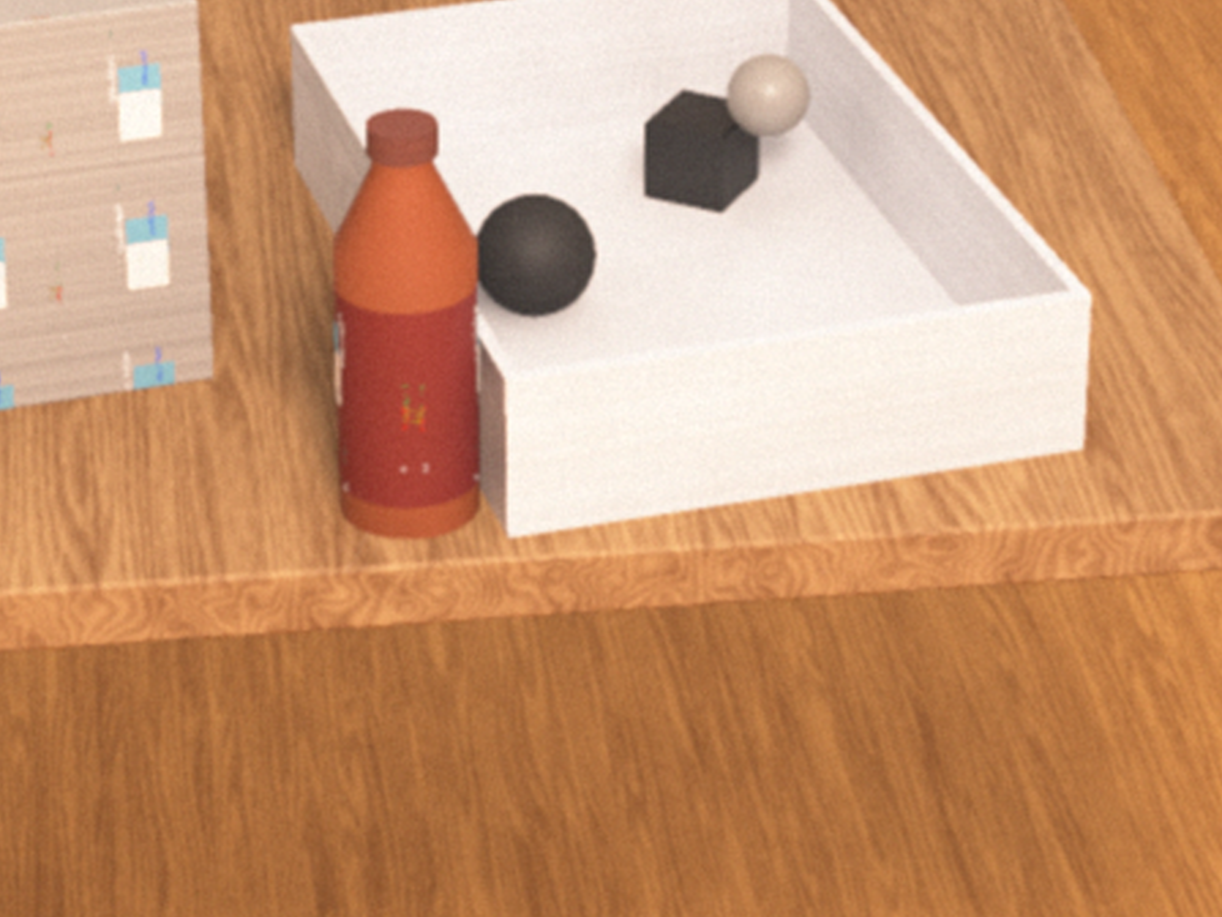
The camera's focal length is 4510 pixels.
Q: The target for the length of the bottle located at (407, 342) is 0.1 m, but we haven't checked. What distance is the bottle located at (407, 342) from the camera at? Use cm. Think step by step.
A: Actual size ~ 18.5 cm
Edges: (401, 110), (410, 538)
Apparent size = sqrt((410 - 401)**2 + (538 - 110)**2) = 428 px
Distance = focal length * actual size / apparent size = 4510 * 18.5 / 428 = 194.9 cm
